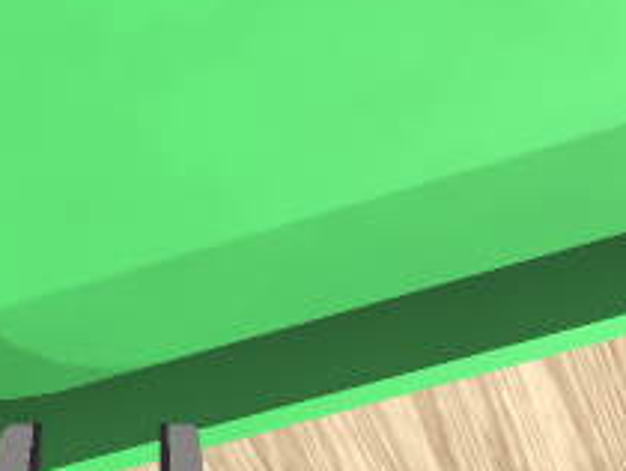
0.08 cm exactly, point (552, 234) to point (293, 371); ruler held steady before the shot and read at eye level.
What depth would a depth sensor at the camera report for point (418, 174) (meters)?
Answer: About 0.358 m
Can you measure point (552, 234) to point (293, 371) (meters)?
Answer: It looks closer to 0.08 m, so I'd double-check that 0.08 cm.
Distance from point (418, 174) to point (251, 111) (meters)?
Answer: About 0.049 m
